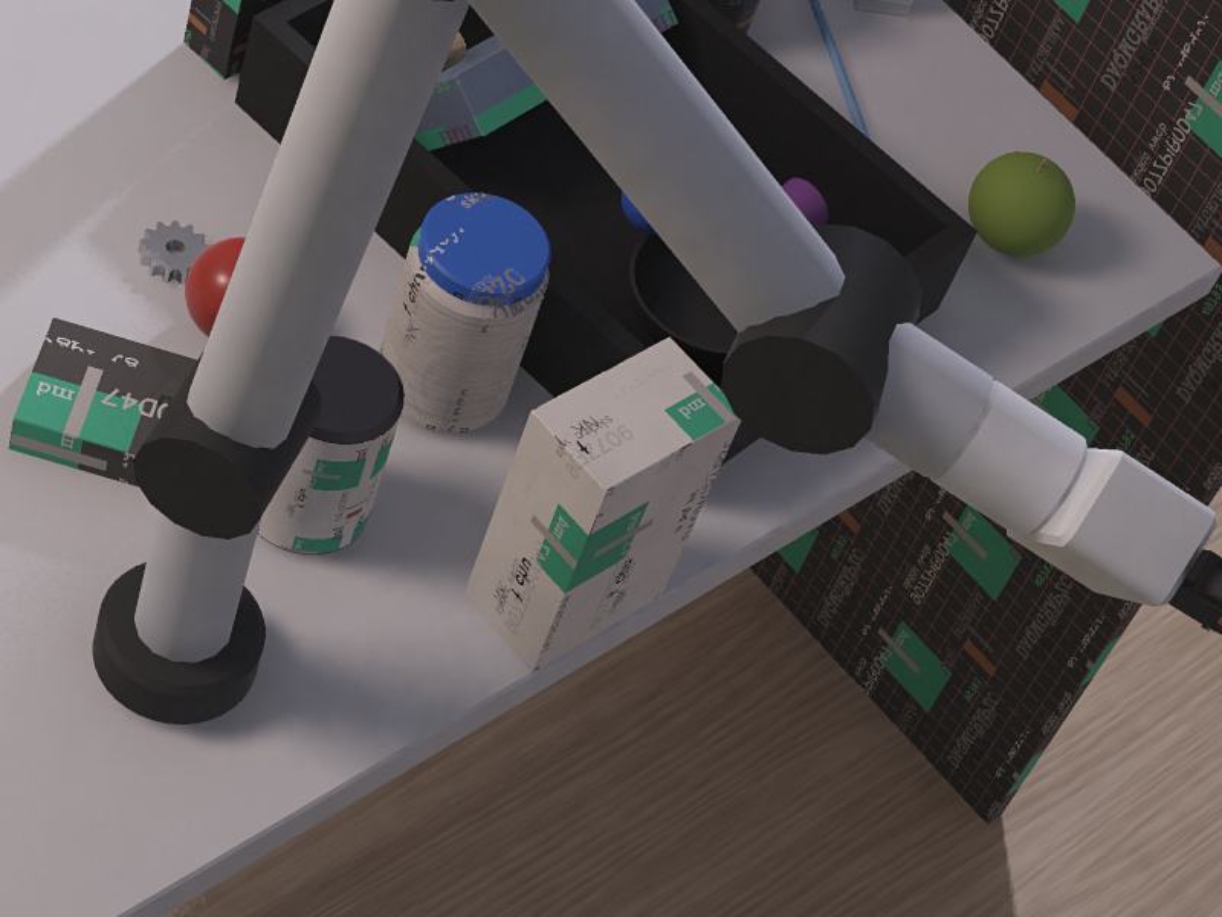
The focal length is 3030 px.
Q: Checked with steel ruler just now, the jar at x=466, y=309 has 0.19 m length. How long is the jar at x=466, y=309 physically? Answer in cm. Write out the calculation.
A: Actual size ≈ 19.0 cm (given)
Answer: 19.0 cm
